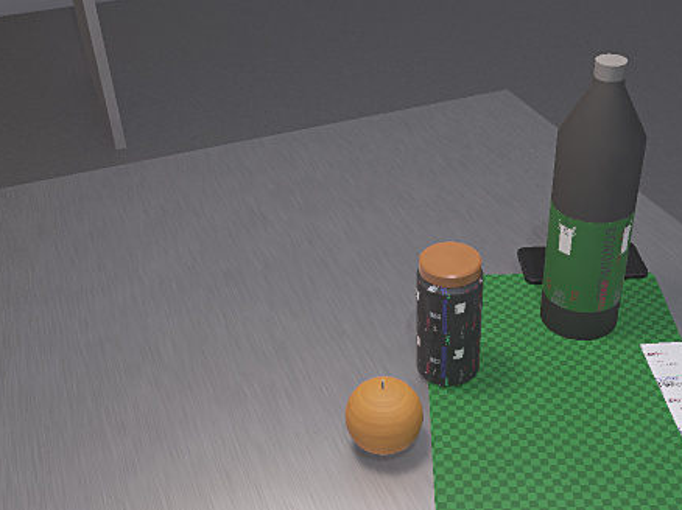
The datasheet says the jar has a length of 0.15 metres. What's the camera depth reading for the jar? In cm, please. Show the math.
Actual size = 15.0 cm, as given
Endpoints: (449, 243), (449, 384)
Size in the image = 384 - 243 = 141 px
Focal length ~ 880 px
Distance from the camera = focal length * actual size / size in the image = 880 * 15.0 / 141 = 93.6 cm
